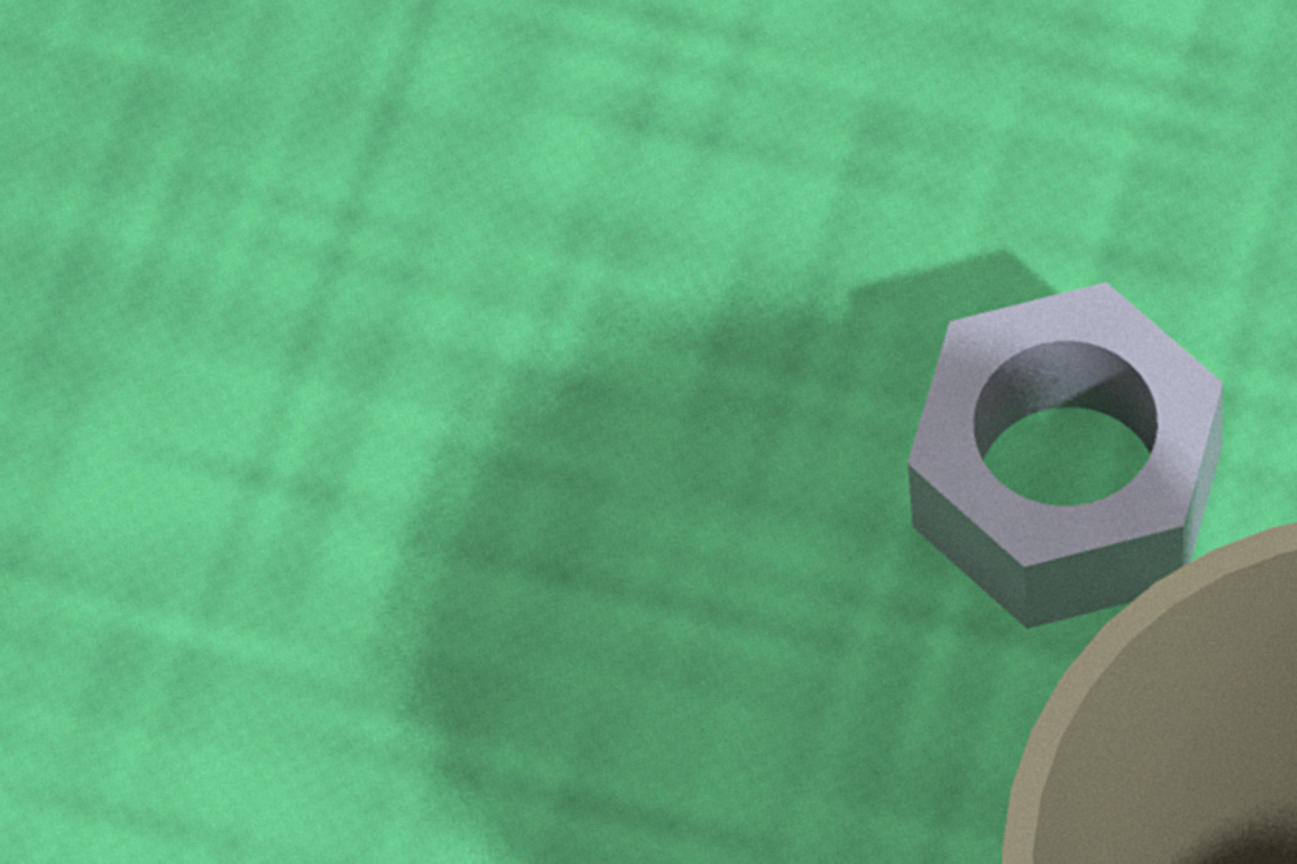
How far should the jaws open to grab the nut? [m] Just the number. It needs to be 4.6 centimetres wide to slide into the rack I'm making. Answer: 0.033
